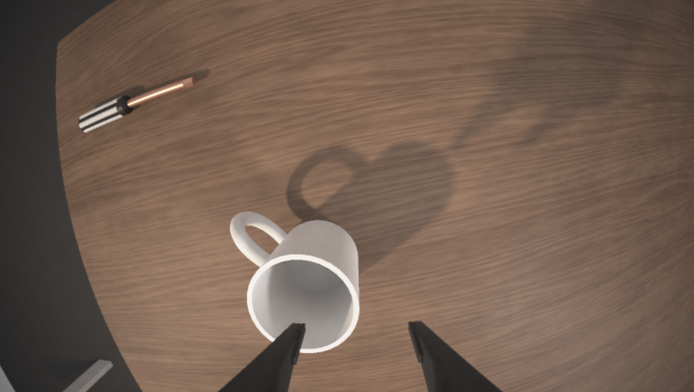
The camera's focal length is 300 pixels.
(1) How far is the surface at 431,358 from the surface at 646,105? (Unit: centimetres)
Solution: 39.5 centimetres
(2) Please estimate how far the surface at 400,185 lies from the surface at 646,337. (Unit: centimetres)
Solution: 48.5 centimetres
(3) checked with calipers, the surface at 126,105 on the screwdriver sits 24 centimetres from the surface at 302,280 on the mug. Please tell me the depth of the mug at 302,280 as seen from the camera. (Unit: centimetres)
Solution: 25.6 centimetres
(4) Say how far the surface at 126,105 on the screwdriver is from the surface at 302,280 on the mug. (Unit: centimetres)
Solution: 24 centimetres
